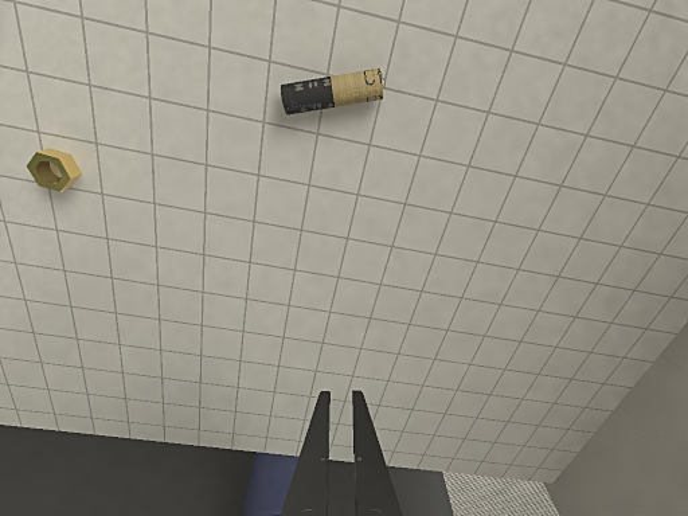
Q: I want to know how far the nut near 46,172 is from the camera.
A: 19.9 centimeters
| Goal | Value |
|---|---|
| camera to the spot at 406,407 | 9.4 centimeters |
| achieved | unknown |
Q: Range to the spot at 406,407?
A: 30.5 centimeters
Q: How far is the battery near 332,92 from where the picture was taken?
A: 17.4 centimeters
